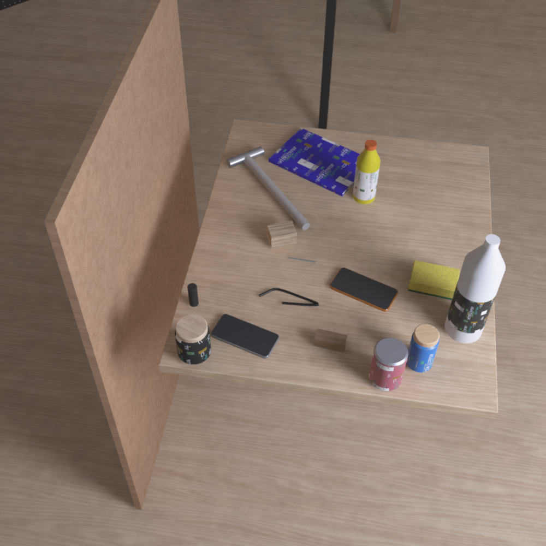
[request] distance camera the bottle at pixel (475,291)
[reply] The camera is 5.4 feet from the bottle at pixel (475,291).
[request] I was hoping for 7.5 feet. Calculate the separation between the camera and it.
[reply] Roughly 5.4 feet from the viewpoint.
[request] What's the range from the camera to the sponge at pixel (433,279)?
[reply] Depth: 6.1 feet.
